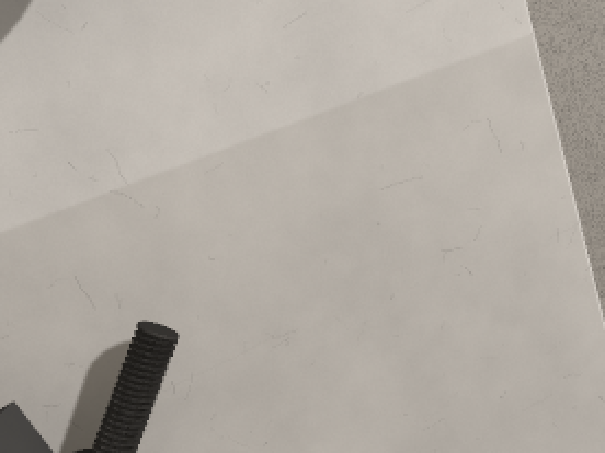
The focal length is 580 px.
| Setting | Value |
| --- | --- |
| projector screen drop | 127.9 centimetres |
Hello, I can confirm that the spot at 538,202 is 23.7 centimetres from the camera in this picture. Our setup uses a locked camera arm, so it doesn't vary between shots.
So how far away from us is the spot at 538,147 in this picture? 23.6 centimetres from the camera.
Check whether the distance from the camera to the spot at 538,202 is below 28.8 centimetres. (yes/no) Yes
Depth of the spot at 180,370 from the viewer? 22.5 centimetres.
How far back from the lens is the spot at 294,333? 22.9 centimetres.
